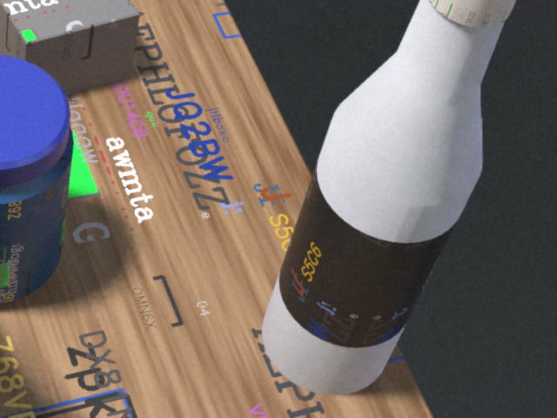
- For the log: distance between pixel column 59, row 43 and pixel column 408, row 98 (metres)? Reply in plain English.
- Taking depth into account, pixel column 59, row 43 and pixel column 408, row 98 are 0.23 metres apart.
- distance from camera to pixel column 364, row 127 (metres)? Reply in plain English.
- Pixel column 364, row 127 sits 0.474 metres from the camera.
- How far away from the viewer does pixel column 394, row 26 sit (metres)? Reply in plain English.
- The distance between the lens and pixel column 394, row 26 is 1.668 metres.
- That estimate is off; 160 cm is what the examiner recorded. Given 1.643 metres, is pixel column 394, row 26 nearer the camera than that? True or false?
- true
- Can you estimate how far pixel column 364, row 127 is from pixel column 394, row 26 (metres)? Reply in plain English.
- The direct distance between pixel column 394, row 26 and pixel column 364, row 127 works out to 1.168 metres.
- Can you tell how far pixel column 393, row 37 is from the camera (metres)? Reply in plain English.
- Pixel column 393, row 37 sits 1.587 metres from the camera.
